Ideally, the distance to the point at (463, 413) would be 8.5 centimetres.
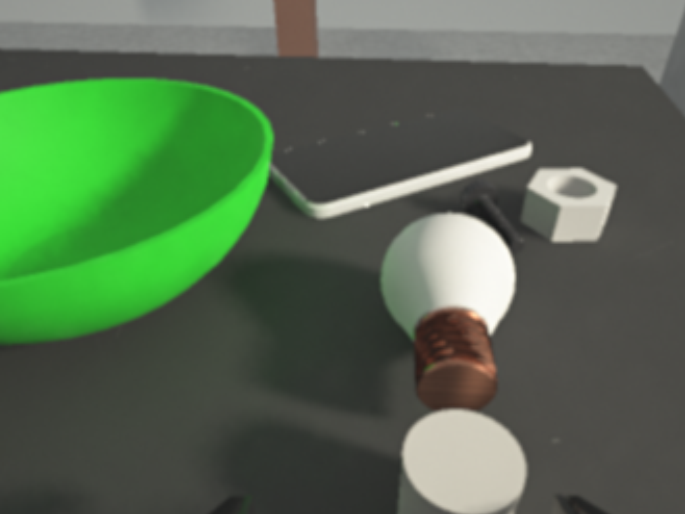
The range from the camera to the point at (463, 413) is 15 centimetres.
